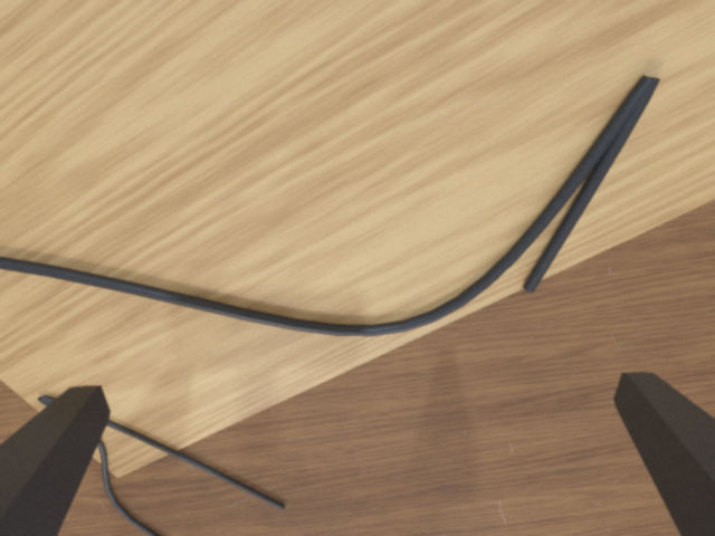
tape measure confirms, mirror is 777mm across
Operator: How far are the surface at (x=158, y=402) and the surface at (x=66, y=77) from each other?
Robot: 161mm
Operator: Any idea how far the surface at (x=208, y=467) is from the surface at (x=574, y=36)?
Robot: 275mm
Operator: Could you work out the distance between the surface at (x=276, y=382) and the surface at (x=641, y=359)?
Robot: 185mm
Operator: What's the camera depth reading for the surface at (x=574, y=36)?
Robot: 188mm
